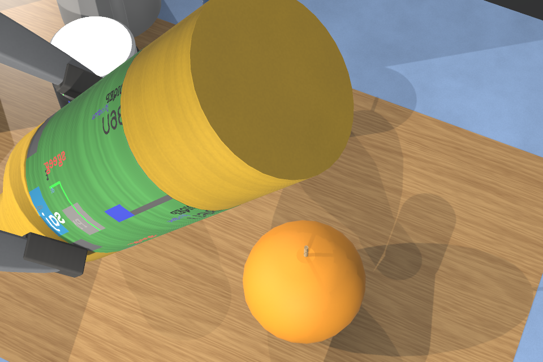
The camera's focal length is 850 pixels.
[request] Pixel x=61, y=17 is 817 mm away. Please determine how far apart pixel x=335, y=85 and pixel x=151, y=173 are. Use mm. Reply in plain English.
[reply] It comes to 71 mm.
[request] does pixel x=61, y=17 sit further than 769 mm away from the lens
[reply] Yes
